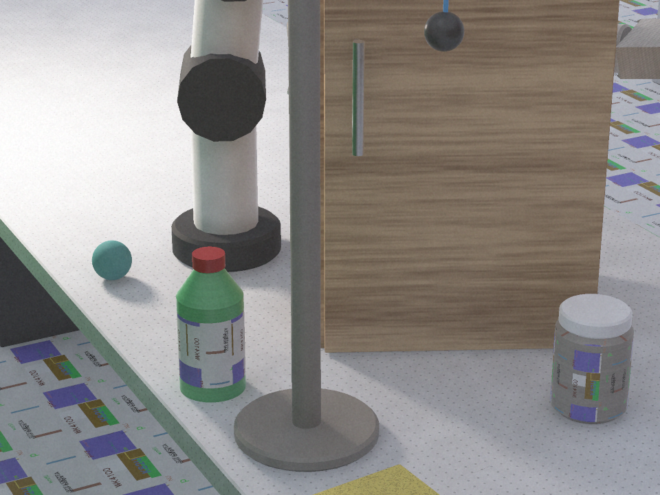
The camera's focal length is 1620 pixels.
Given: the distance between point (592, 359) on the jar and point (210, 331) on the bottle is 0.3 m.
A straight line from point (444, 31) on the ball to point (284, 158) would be 0.8 m long.
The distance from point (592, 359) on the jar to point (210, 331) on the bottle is 0.3 m.
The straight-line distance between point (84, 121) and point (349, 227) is 0.7 m.
